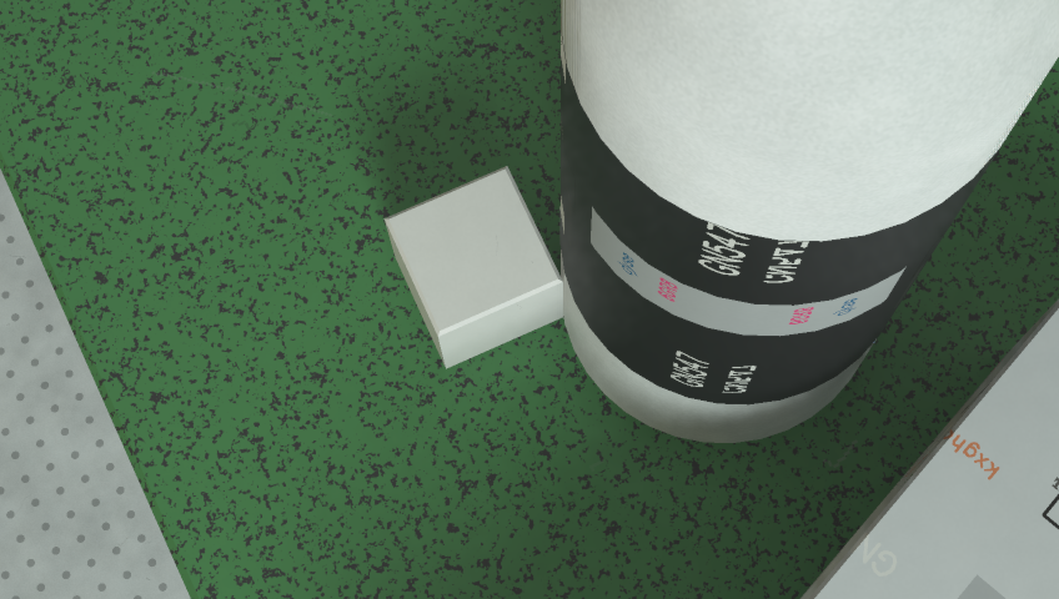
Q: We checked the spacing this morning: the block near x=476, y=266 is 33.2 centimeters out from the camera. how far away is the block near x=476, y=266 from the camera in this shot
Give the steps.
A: Distance: about 33.2 cm (given)
Answer: 33.2 cm
